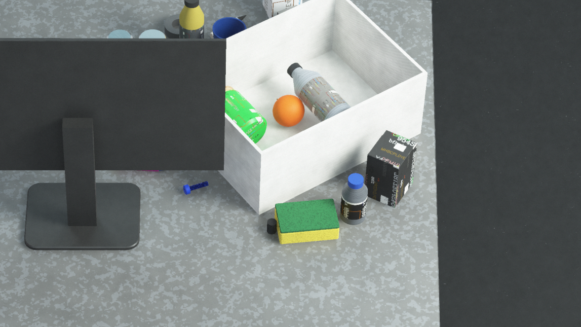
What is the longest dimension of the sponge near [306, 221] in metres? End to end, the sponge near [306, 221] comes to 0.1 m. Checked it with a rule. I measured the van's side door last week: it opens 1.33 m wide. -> 0.1 m
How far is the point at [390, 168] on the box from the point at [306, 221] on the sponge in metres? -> About 0.16 m
